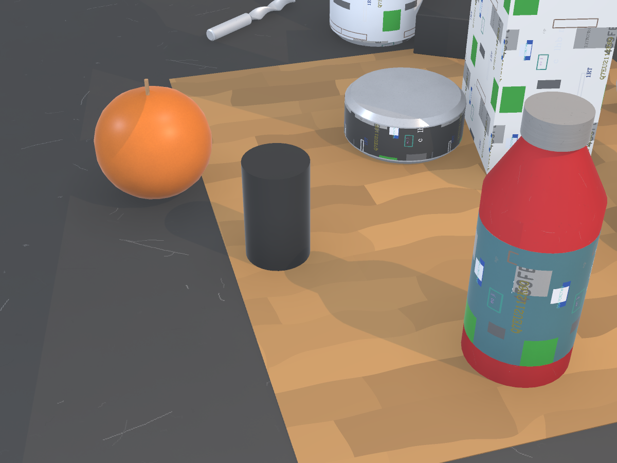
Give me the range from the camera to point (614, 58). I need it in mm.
around 751 mm

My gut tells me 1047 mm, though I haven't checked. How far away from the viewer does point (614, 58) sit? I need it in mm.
around 751 mm

